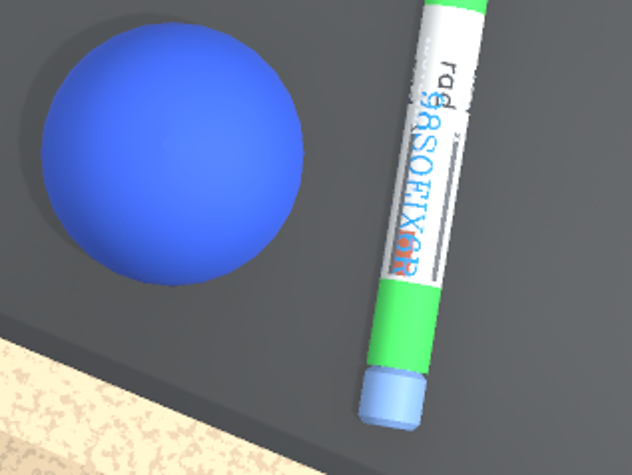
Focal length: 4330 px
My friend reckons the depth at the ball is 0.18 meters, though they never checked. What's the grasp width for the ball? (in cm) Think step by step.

Distance: about 61.5 cm
Edge pixels: (80, 245), (264, 61)
Span in pixels = sqrt((264 - 80)^2 + (245 - 61)^2) = 260 px
True span = distance * span in pixels / focal length = 61.5 * 260 / 4330 = 3.7 cm
